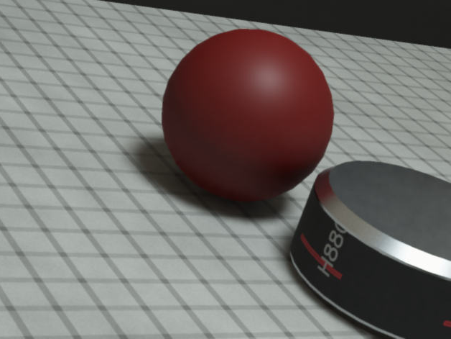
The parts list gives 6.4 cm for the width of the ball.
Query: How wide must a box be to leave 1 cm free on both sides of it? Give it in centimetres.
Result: Going by the figure you gave, it's 8.4 cm.
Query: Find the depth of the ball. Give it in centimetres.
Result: The camera is separated from the ball by 47.1 cm.
